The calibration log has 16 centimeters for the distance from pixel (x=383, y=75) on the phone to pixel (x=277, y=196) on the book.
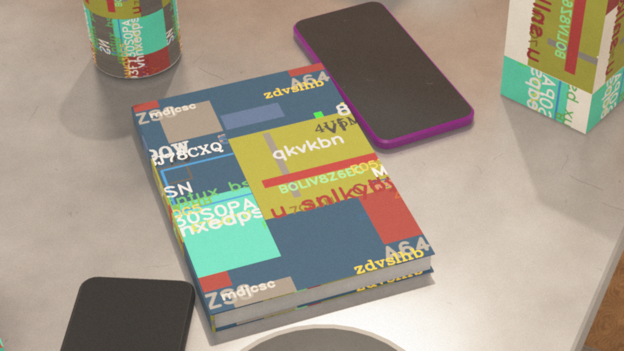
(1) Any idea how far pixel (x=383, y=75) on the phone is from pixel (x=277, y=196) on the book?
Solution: 16 centimeters
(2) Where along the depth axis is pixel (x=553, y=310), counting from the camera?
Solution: 73.8 centimeters
